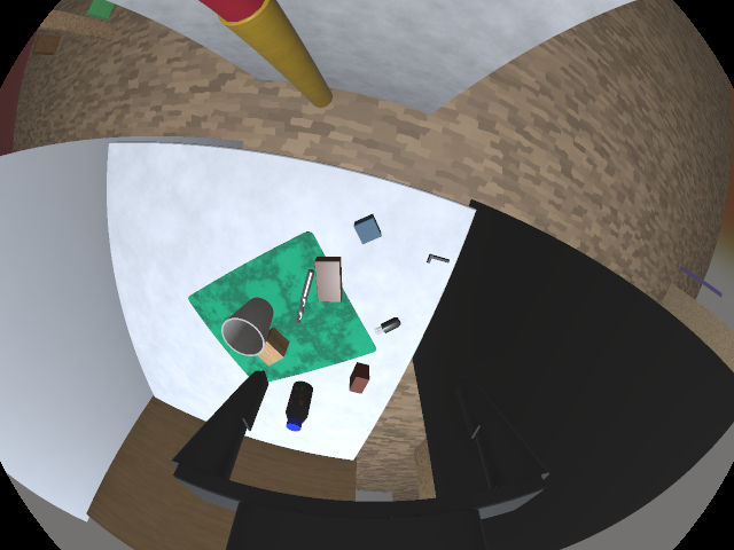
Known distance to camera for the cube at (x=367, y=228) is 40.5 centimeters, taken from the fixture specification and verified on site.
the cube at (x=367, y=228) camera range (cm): 40.5
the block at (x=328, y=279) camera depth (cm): 45.2
